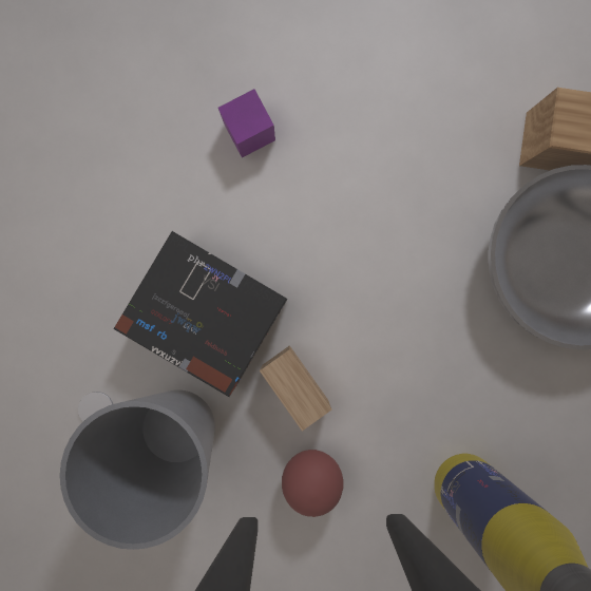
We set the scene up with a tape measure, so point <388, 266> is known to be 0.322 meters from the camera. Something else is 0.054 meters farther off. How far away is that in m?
0.376

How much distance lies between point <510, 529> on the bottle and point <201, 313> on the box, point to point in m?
0.209

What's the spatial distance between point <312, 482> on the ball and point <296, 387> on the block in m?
0.06

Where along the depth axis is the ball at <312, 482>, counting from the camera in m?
0.278

